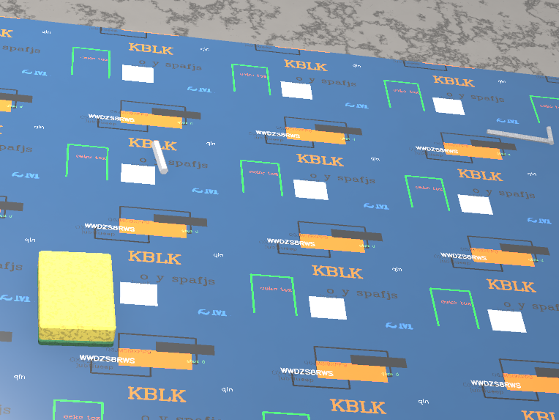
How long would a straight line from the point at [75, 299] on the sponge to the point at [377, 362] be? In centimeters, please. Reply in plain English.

A straight line from the point at [75, 299] on the sponge to the point at [377, 362] would be 29 centimetres long.

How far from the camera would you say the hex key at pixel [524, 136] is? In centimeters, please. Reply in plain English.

The hex key at pixel [524, 136] sits 177 centimetres from the camera.

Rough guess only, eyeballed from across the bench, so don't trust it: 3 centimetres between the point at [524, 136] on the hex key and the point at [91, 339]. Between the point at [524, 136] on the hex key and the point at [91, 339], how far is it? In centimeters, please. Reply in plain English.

The distance from the point at [524, 136] on the hex key to the point at [91, 339] is 63 centimetres.

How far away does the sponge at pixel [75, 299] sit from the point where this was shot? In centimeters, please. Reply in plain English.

The camera sees the sponge at pixel [75, 299] at a depth of 140 centimetres.

